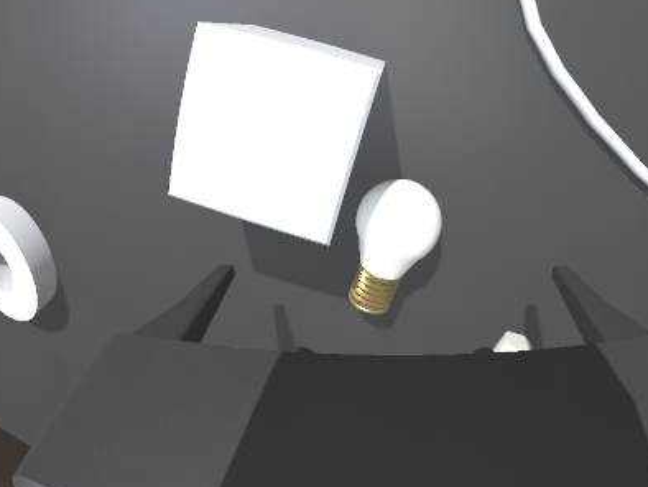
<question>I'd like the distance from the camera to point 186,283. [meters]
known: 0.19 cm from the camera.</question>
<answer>I think there's been a mix-up: it looks like 0.19 m, not 0.19 cm.</answer>
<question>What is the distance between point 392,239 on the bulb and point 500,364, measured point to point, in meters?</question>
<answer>0.07 m</answer>
